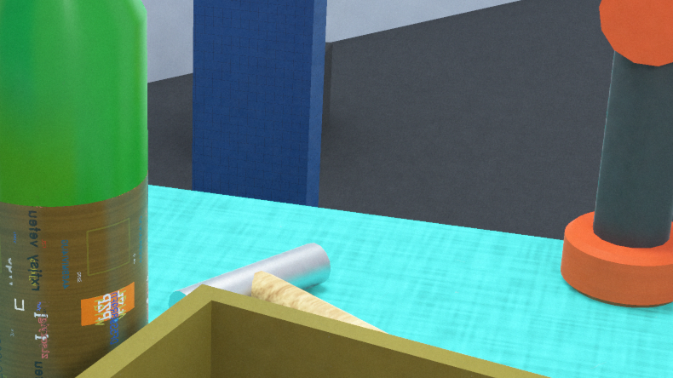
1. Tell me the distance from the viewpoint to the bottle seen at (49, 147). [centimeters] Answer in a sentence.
The depth of the bottle seen at (49, 147) is 64 centimetres.
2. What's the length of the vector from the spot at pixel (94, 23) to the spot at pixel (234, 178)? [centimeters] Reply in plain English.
Straight-line distance, the spot at pixel (94, 23) to the spot at pixel (234, 178): 196 centimetres.
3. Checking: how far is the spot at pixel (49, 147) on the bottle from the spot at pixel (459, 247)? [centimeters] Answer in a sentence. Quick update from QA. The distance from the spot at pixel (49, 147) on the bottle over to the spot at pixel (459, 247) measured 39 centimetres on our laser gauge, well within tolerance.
The distance from the spot at pixel (49, 147) on the bottle to the spot at pixel (459, 247) is 39 centimetres.
